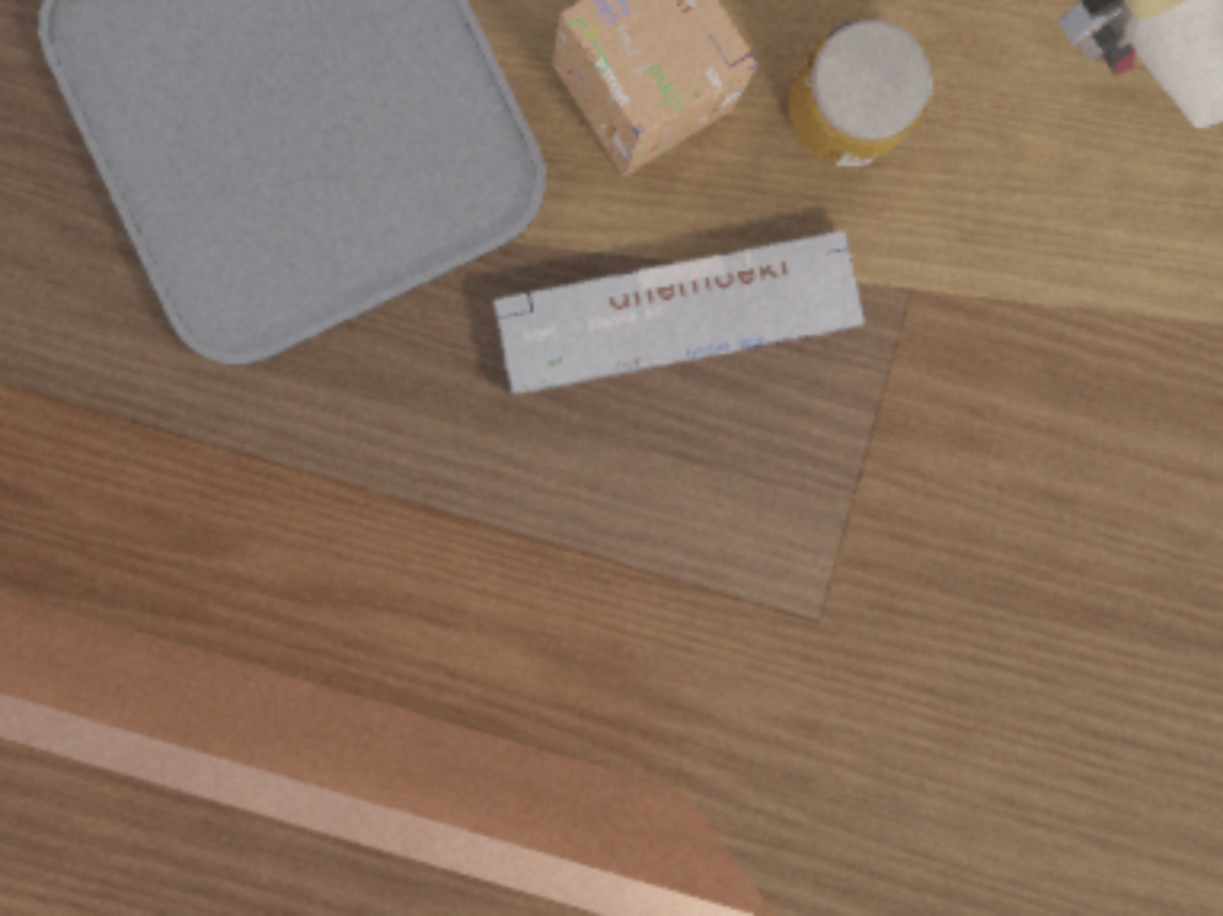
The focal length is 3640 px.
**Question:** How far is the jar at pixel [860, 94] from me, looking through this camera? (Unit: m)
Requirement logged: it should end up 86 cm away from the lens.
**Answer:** 1.77 m.

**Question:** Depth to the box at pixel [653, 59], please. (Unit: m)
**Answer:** 1.71 m.

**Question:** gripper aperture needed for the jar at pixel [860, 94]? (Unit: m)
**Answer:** 0.06 m.

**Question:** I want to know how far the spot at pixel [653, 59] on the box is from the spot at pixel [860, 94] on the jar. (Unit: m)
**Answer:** 0.12 m.

